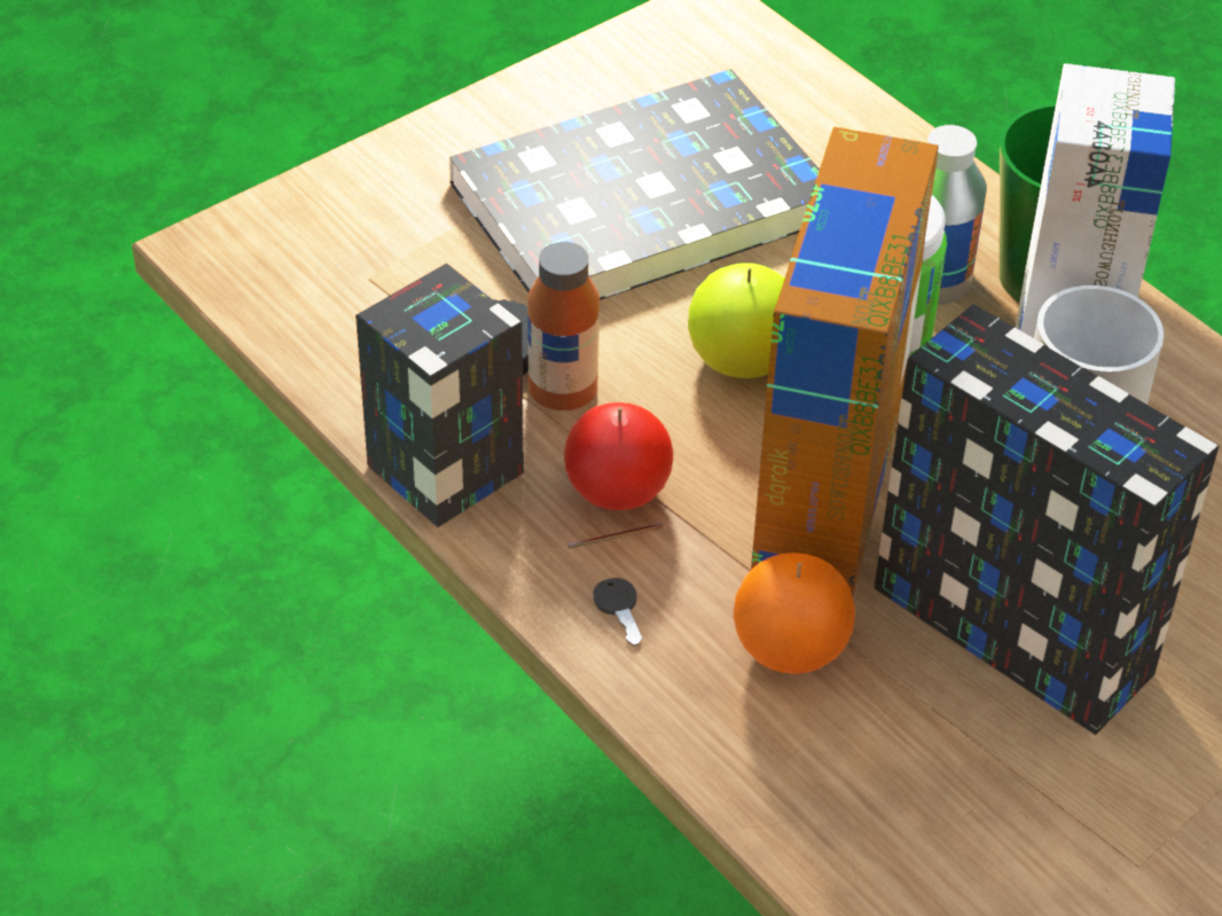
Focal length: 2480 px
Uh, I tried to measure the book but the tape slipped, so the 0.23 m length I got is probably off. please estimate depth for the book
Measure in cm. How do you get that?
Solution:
Actual size: about 22.3 cm
Edges: (489, 238), (796, 143)
Apparent size = sqrt((796 - 489)^2 + (238 - 143)^2) = 321 px
Distance from the camera = focal length * actual size / apparent size = 2480 * 22.3 / 321 = 172.3 cm
